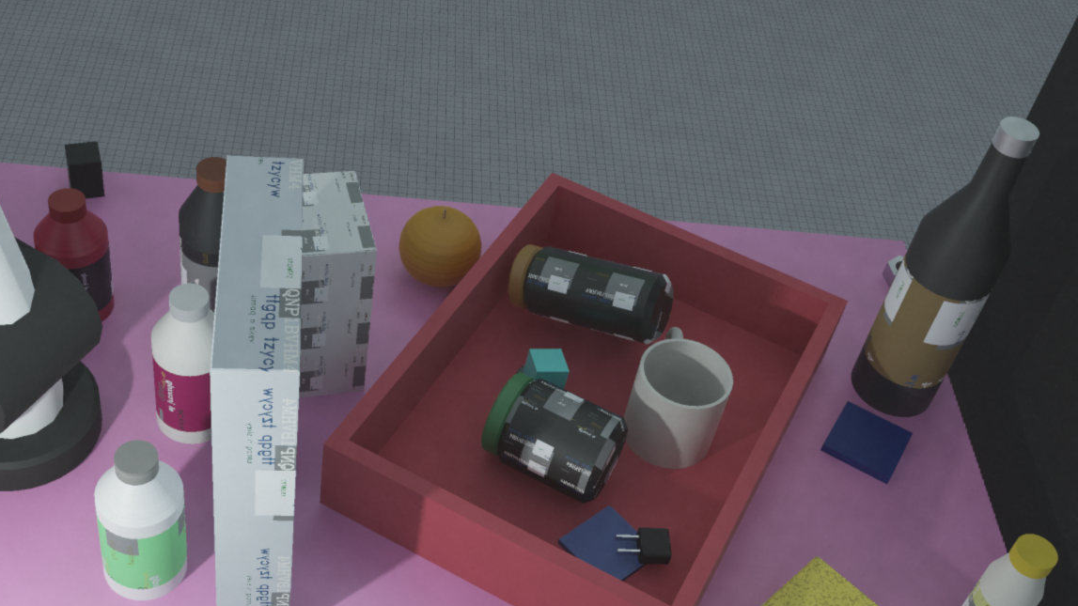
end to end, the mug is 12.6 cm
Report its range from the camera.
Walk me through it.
True span ≈ 12.6 cm, as given
Opposite edges: (652, 463), (698, 343)
Span in pixels = √((698 − 652)² + (463 − 343)²) = 129 px
Focal length ≈ 1370 px
Distance from the camera = focal length × true span / span in pixels = 1370 × 12.6 / 129 = 133.8 cm
